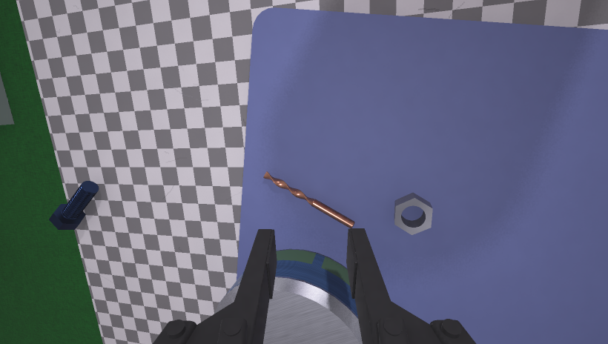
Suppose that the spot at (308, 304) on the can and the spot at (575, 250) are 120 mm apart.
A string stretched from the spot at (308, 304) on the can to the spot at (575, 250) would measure 120 mm.
